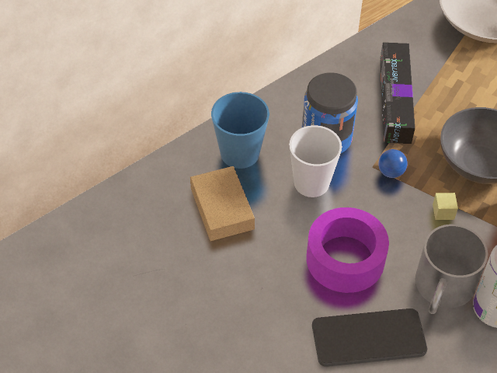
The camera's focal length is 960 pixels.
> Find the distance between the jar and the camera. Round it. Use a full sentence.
In camera coordinates, the jar has a depth of 1.4 meters.
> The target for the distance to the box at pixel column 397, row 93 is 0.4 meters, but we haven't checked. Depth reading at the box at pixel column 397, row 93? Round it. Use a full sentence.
The camera is separated from the box at pixel column 397, row 93 by 1.5 meters.
